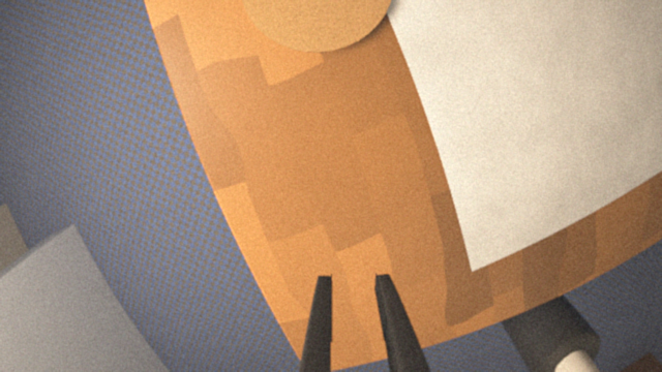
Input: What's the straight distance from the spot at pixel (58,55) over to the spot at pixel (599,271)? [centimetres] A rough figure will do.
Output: 135cm.
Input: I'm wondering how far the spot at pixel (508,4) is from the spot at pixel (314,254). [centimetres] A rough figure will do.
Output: 23cm.
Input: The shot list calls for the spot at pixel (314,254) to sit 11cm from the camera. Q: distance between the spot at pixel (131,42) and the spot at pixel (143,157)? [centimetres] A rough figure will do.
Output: 34cm.
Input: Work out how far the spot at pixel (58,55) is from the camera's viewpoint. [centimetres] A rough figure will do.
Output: 79cm.
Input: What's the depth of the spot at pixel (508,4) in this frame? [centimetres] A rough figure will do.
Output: 19cm.
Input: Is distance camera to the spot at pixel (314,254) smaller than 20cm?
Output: No.
